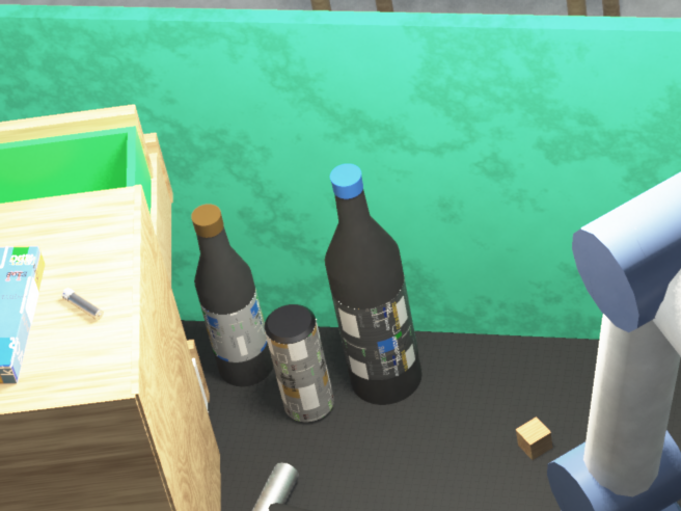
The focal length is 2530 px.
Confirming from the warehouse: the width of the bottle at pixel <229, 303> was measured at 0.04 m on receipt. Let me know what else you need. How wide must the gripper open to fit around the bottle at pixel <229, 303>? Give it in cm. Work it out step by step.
True span = 4.0 cm (as stated)
There's nothing to calculate: the width is 4.0 cm.
